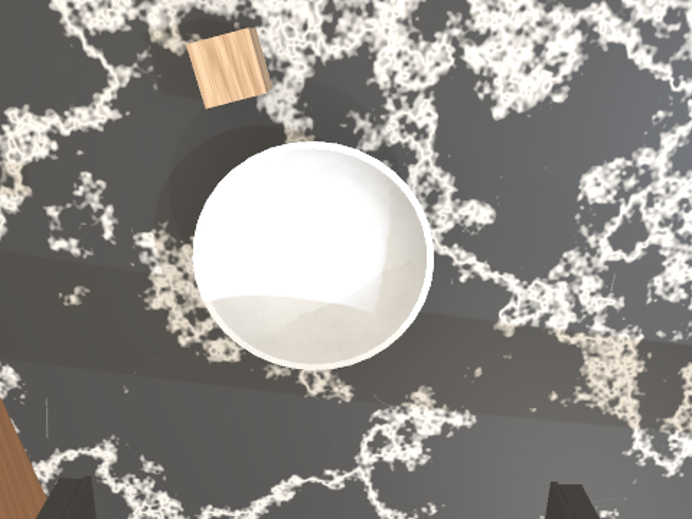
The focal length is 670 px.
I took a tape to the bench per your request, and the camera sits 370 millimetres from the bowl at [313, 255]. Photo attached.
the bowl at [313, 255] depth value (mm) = 370
